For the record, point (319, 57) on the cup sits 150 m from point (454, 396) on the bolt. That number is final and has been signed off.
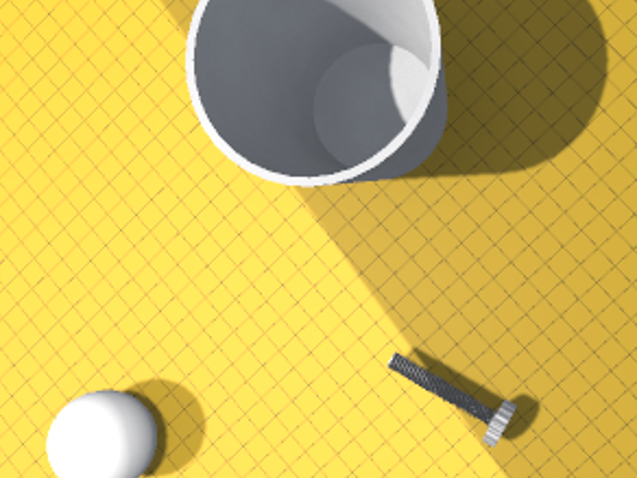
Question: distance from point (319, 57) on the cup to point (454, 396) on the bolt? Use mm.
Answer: That 150 m doesn't fit this picture. I'd estimate 152 mm.

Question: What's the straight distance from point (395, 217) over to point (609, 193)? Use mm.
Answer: 91 mm

